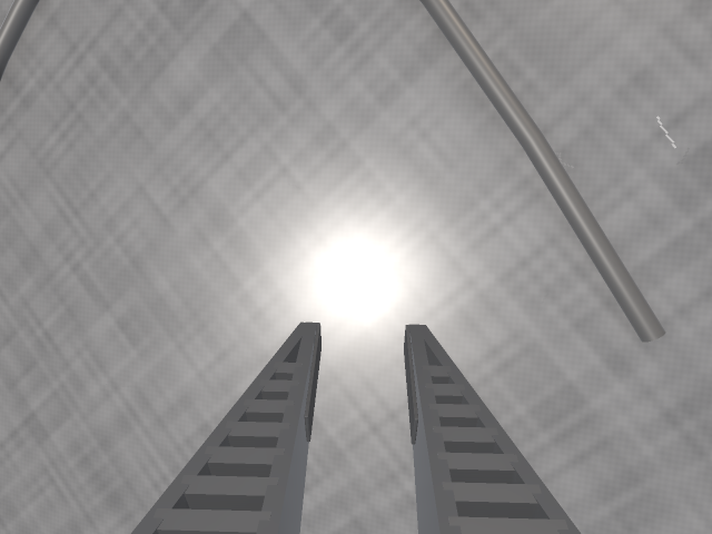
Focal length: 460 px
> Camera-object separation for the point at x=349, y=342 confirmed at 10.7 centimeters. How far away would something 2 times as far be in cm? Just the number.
21.4
